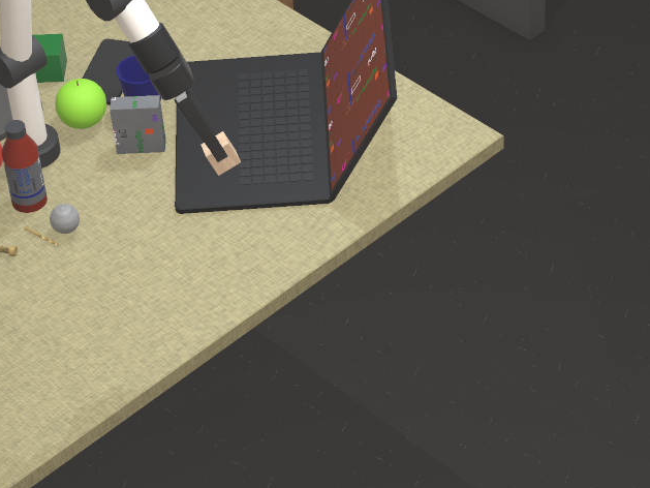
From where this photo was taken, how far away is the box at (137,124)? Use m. Approx. 3.5 m.
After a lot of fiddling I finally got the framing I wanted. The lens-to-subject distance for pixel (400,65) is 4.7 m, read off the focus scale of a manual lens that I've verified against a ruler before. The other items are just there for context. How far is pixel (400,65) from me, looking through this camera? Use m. 4.7 m.
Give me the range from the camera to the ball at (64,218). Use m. Approx. 3.4 m.
